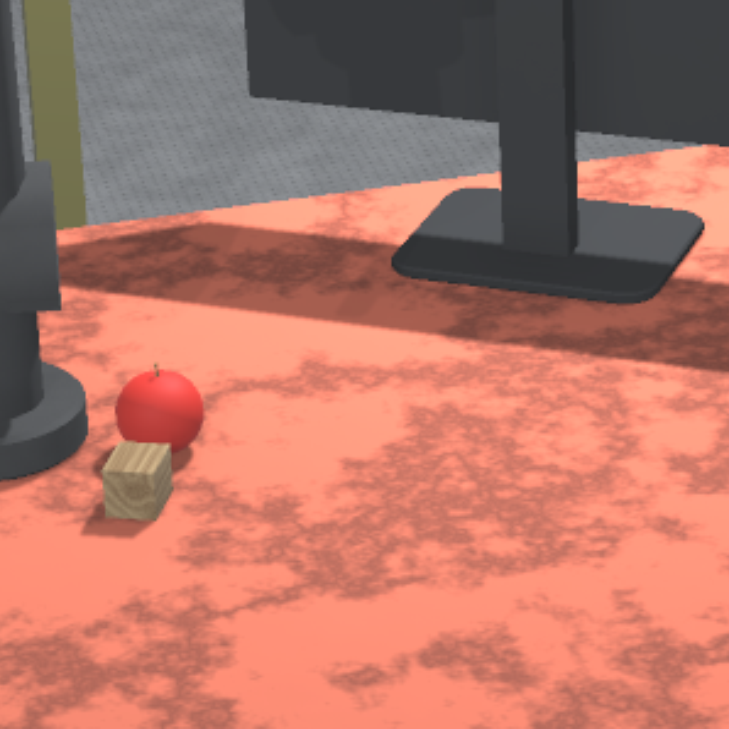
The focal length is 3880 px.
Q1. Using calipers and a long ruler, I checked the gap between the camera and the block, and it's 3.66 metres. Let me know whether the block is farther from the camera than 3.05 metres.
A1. yes

